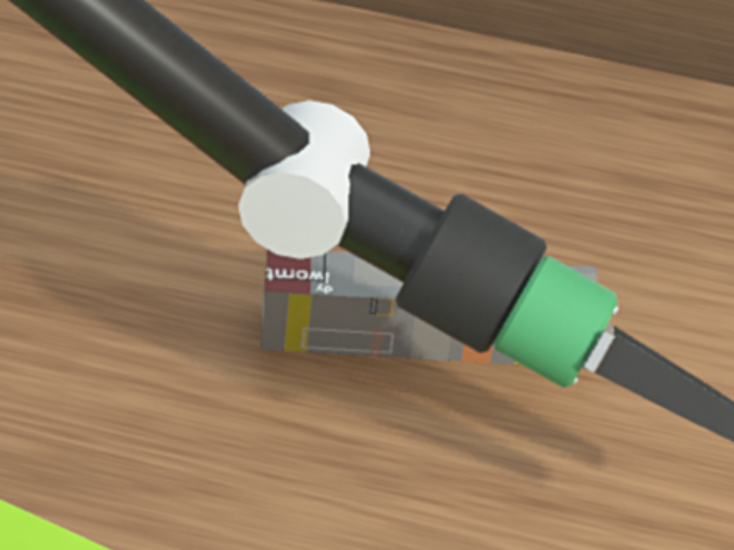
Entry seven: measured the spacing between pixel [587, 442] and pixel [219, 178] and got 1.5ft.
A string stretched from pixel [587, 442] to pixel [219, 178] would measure 1.5ft.
